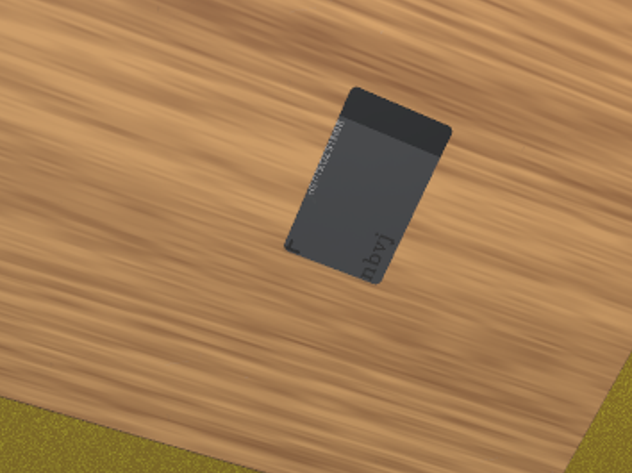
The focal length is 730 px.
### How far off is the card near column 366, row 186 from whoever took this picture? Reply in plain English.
The card near column 366, row 186 is at a depth of 36.4 cm.

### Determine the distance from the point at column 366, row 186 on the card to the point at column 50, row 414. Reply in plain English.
Measured point to point, the point at column 366, row 186 on the card and the point at column 50, row 414 are 94.1 cm apart.

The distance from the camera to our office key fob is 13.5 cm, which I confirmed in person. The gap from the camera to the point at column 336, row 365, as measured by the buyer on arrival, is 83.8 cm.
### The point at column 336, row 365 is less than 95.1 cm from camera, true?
yes

